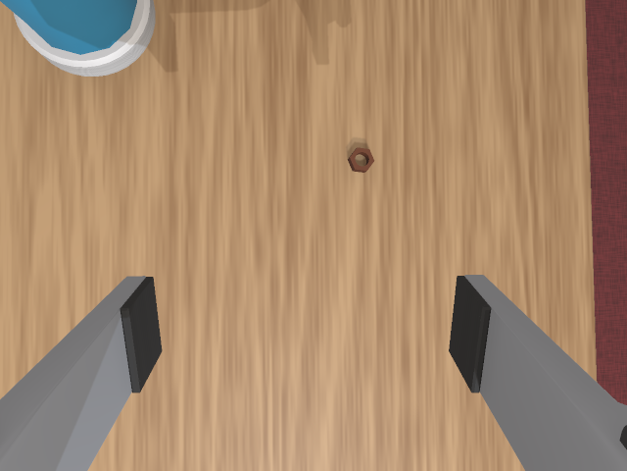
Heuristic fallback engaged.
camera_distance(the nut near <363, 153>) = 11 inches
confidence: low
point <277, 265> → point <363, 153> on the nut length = 4.1 inches.
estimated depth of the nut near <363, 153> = 13.1 inches.
